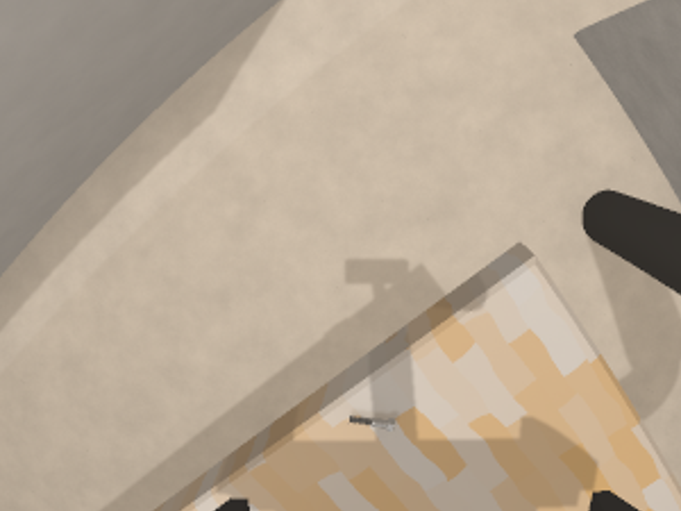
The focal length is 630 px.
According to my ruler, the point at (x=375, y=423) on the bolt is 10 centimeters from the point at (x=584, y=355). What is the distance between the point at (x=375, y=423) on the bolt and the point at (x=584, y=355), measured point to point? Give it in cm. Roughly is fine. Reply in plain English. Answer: I'll go with the given 10 centimeters.
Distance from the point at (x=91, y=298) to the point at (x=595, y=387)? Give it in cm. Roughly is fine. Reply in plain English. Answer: 124 centimeters
